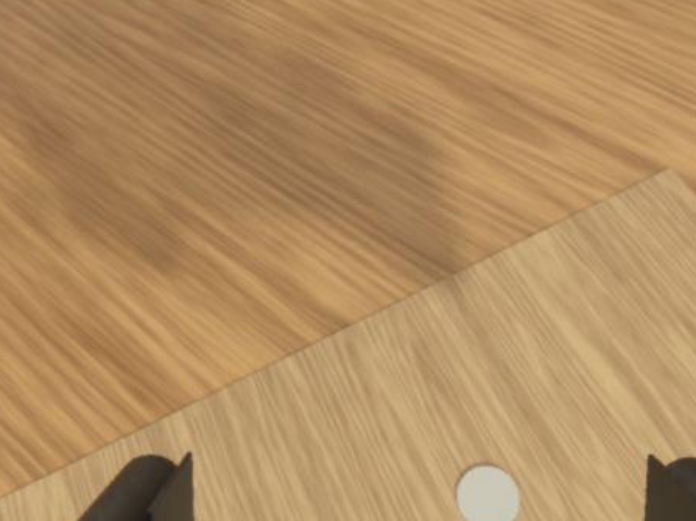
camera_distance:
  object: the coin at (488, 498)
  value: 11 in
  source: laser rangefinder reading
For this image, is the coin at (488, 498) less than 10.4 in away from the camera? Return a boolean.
False
